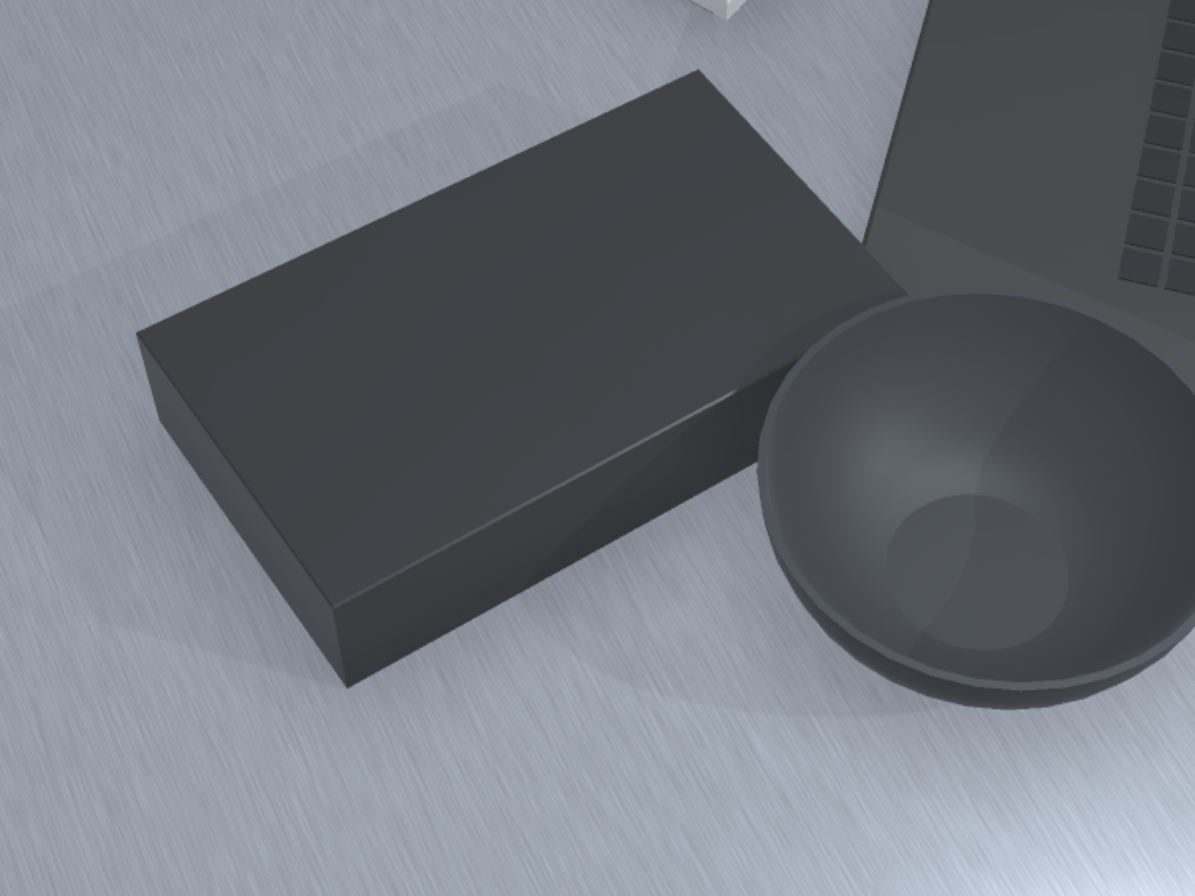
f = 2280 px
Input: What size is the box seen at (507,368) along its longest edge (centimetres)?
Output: 24.6 cm.
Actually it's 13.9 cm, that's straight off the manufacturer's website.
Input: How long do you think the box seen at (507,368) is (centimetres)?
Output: It's 13.9 cm long.
